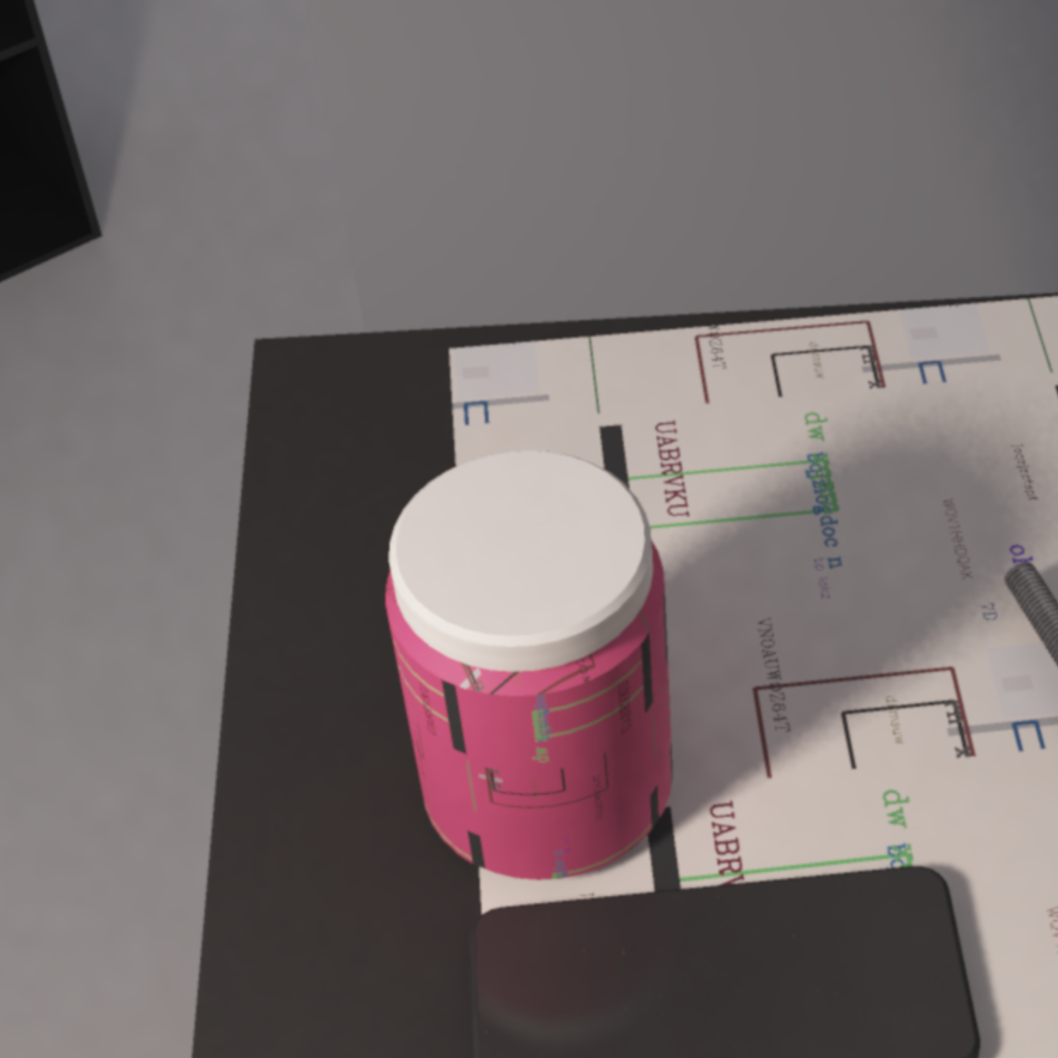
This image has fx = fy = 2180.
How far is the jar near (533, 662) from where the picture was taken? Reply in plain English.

60.1 cm, roughly.

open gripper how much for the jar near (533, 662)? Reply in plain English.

Somewhere near 7.7 cm.

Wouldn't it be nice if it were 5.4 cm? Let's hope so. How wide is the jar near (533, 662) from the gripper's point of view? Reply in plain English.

Approximately 7.7 cm.

